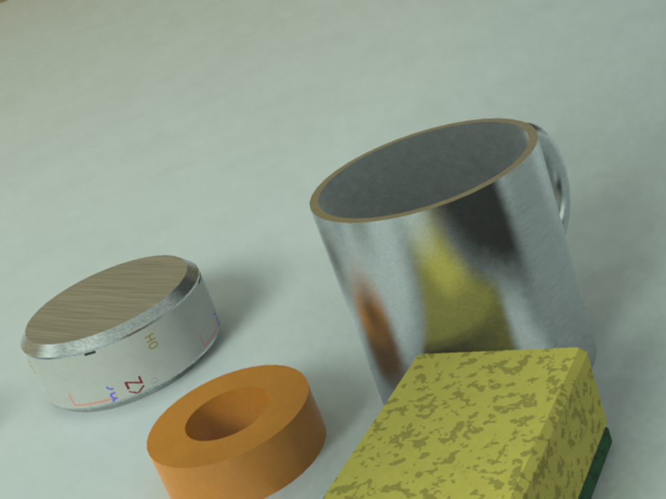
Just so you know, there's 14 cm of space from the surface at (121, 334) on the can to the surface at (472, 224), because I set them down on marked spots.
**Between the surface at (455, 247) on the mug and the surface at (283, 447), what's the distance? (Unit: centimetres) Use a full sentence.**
The straight-line distance between the surface at (455, 247) on the mug and the surface at (283, 447) is 7 cm.

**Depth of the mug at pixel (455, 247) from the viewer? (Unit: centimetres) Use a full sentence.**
The z-distance from the camera to the mug at pixel (455, 247) is 25 cm.

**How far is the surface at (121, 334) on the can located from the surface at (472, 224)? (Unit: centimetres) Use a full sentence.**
Measured in 3D, the distance from the surface at (121, 334) on the can to the surface at (472, 224) is 14 cm.

